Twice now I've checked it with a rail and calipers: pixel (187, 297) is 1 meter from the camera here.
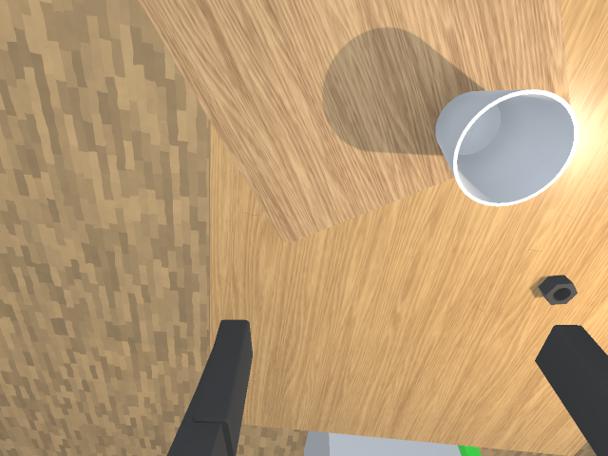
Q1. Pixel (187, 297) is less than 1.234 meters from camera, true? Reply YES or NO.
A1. YES

